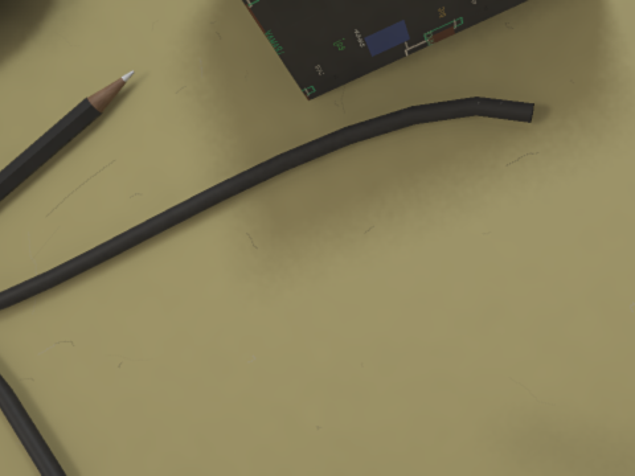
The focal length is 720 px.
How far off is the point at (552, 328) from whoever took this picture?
8.5 inches

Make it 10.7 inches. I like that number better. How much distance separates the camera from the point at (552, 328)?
8.5 inches

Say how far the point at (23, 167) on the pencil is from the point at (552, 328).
7.9 inches

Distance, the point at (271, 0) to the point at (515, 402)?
5.4 inches

